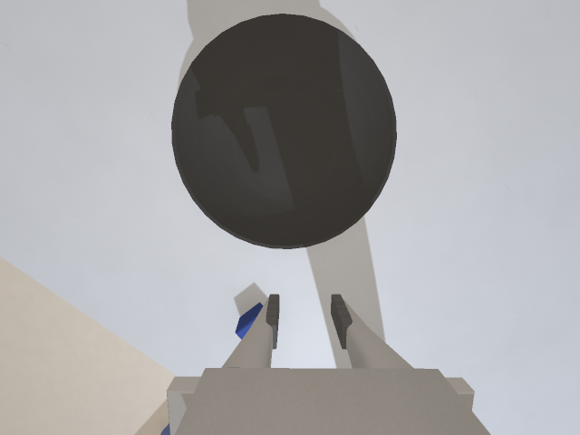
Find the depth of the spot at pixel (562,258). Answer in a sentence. Relative to the camera, the spot at pixel (562,258) sits at a depth of 24.8cm.
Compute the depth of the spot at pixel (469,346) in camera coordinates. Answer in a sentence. The camera sees the spot at pixel (469,346) at a depth of 26.1cm.
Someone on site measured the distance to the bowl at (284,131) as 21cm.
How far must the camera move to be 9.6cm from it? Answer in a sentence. That would be 11.4cm.
